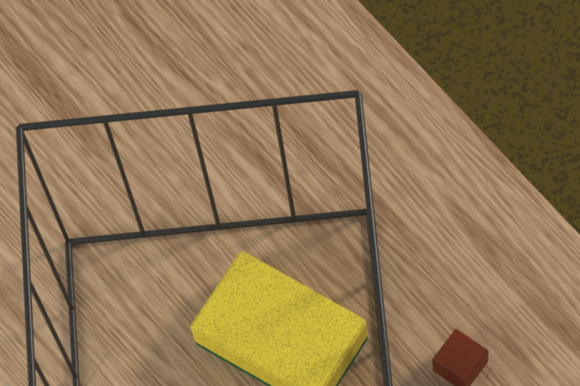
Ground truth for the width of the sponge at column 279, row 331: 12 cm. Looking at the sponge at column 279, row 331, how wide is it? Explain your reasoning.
True size = 12.0 cm (as stated)
Answer: 12.0 cm
